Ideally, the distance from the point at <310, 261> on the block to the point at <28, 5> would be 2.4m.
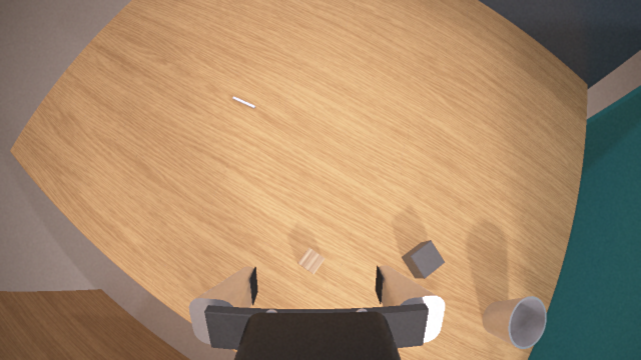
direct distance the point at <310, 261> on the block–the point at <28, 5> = 2.617m
